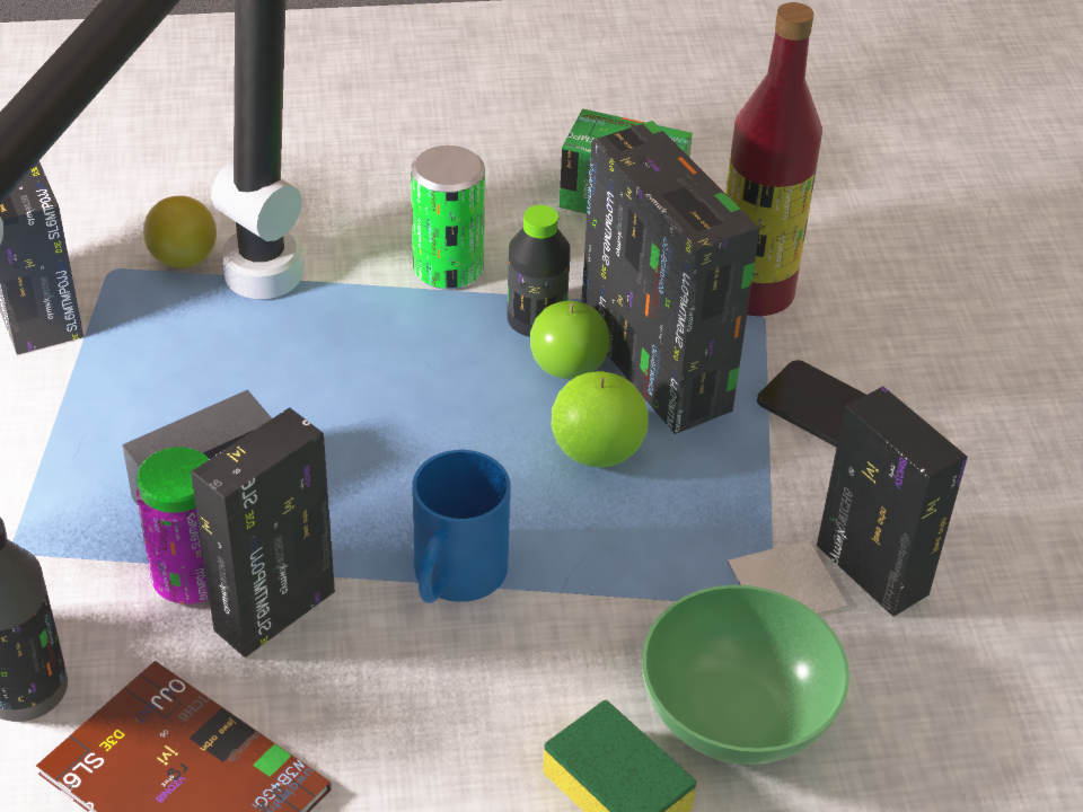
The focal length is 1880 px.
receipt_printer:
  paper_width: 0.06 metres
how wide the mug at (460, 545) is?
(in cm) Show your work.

Distance from the camera: about 143.9 cm
Edge pixels: (413, 526), (509, 526)
Size in the image = 509 - 413 = 96 px
True size = distance from the camera * size in the image / focal length = 143.9 * 96 / 1880 = 7.3 cm
